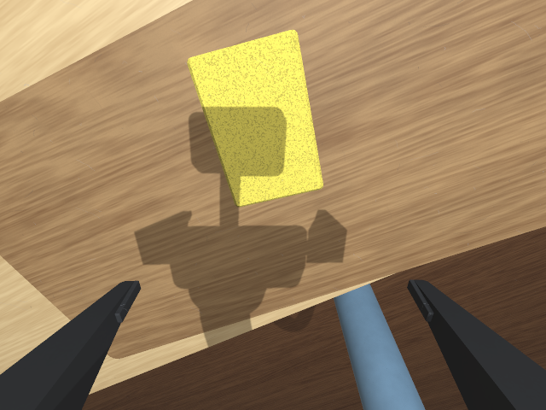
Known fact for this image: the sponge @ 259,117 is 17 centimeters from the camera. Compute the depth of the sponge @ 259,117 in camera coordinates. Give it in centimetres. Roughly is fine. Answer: 17 centimeters
